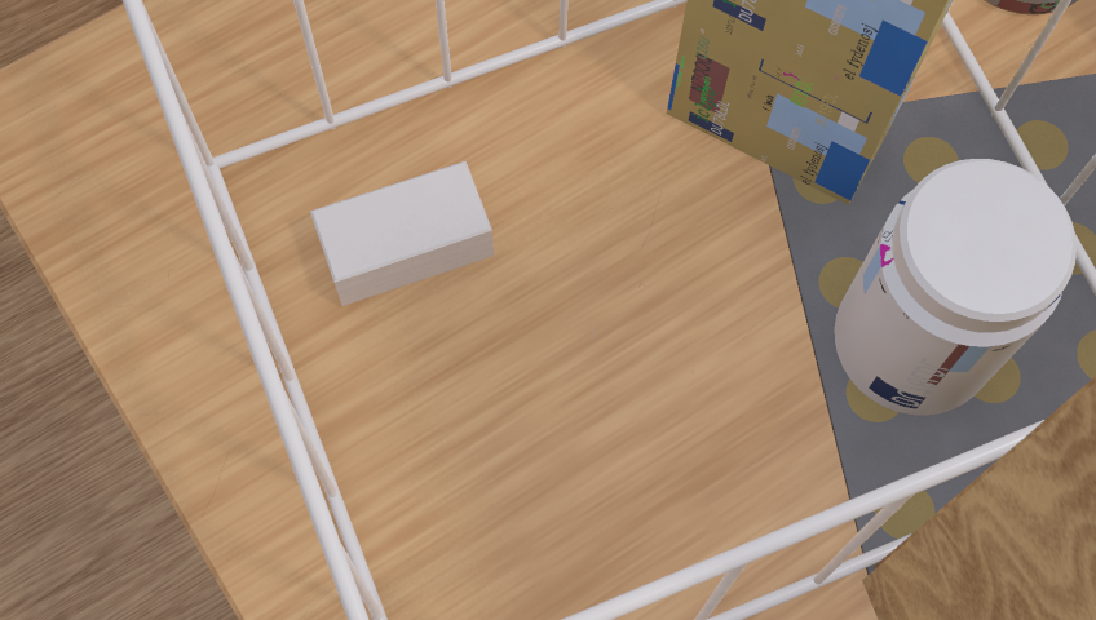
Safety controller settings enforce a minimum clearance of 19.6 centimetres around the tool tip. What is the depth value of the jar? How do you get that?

Actual span ≈ 6.1 cm
Edge pixels: (885, 223), (1017, 349)
Apparent span = sqrt((1017 - 885)^2 + (349 - 223)^2) = 182 px
Focal length ≈ 1520 px
Distance = focal length * actual span / apparent span = 1520 * 6.1 / 182 = 50.9 cm
